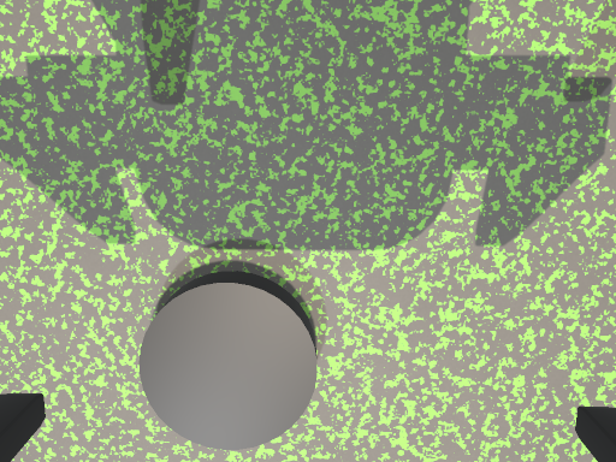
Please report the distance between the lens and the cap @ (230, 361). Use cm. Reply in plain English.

The cap @ (230, 361) is at a depth of 14.7 cm.

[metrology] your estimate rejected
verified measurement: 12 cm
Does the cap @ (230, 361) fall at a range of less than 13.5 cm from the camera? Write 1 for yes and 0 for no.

1

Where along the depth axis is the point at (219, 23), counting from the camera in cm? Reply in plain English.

Along the camera's viewing axis, the point at (219, 23) is 11.7 cm out.

